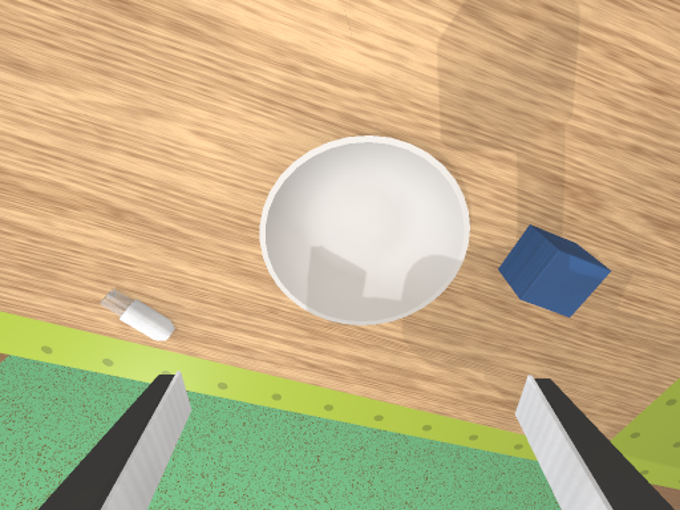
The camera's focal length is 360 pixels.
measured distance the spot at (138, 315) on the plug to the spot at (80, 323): 57 millimeters
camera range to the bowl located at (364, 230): 215 millimeters
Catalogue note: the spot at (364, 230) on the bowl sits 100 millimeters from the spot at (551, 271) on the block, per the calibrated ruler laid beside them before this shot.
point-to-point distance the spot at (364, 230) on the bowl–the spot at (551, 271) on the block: 100 millimeters
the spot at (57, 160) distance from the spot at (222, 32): 114 millimeters
